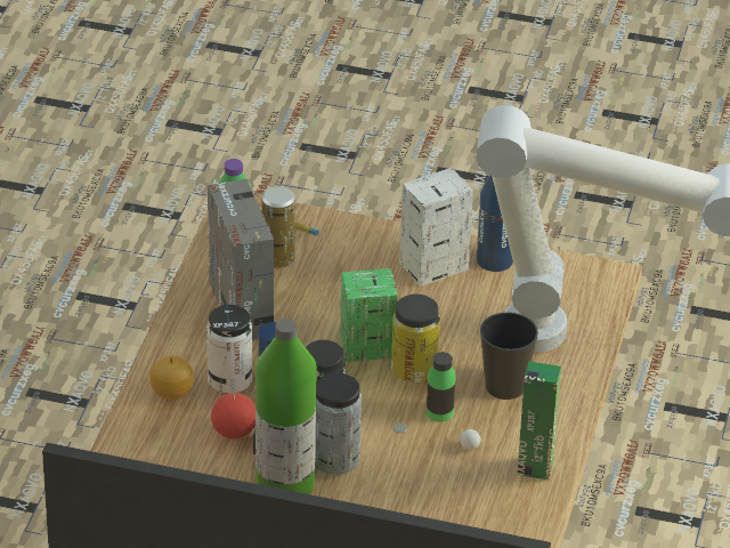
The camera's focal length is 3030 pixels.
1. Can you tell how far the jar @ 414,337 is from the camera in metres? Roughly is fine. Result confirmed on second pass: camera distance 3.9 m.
3.9
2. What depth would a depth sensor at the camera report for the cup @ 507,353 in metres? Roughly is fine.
3.9
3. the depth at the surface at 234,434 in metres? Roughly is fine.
3.8
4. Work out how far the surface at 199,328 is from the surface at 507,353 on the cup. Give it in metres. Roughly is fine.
0.4
